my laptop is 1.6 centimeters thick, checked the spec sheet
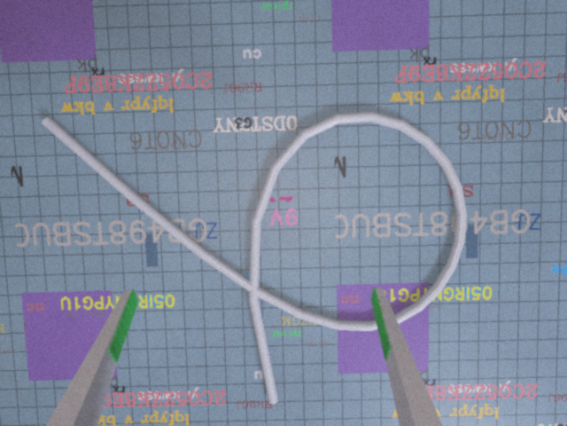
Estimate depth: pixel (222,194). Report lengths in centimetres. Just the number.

20.9

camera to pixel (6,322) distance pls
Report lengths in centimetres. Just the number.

21.6

